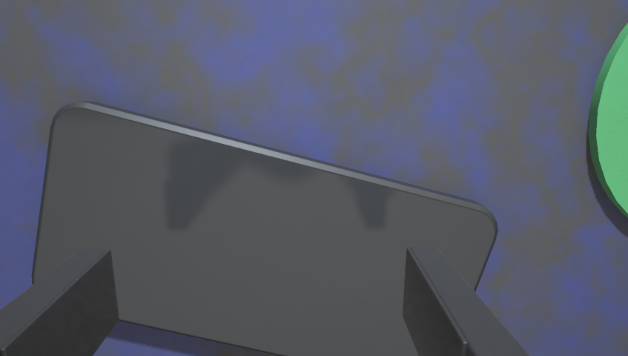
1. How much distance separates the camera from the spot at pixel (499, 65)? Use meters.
0.138 m
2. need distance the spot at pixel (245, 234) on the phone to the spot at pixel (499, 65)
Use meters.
0.099 m
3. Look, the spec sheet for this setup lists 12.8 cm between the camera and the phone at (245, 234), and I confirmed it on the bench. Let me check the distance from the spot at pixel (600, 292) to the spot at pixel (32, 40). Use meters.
0.194 m
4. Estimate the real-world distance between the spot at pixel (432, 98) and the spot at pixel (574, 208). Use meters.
0.06 m
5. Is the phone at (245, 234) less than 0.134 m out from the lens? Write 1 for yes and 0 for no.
1
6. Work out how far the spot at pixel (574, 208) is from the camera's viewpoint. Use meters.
0.137 m
